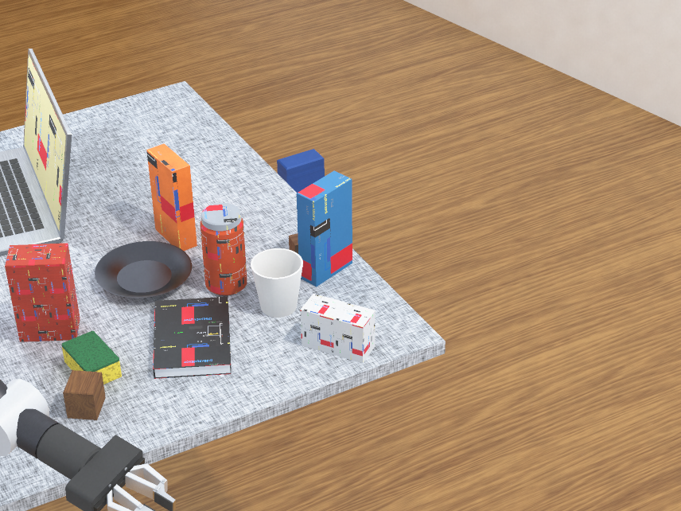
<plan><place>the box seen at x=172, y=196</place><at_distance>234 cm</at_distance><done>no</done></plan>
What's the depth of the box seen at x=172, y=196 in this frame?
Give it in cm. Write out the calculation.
Actual span ≈ 18.1 cm
Edge pixels: (166, 145), (178, 247)
Apparent span = √((178 - 166)² + (247 - 145)²) = 103 px
Focal length ≈ 1400 px
Depth = focal length × actual span / apparent span = 1400 × 18.1 / 103 = 246.0 cm
